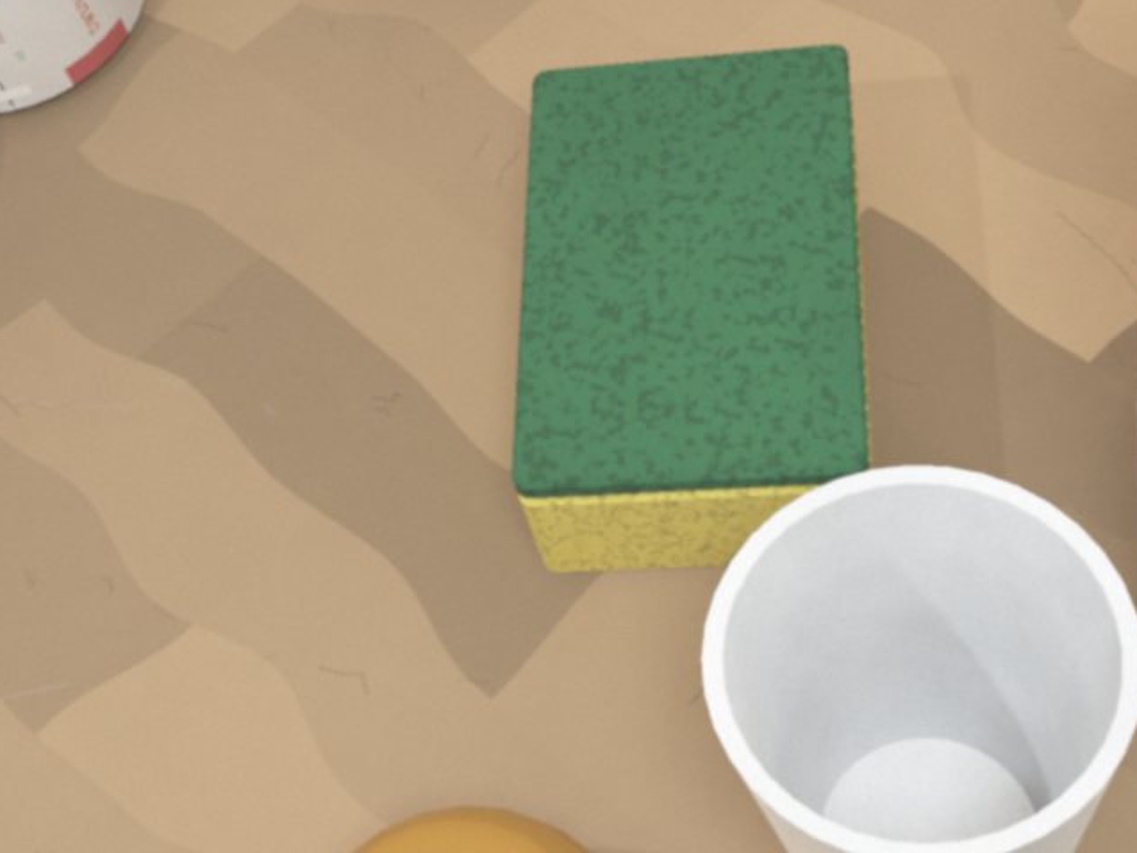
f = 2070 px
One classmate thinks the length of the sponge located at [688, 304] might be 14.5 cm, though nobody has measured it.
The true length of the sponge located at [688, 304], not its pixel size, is 11.2 cm.
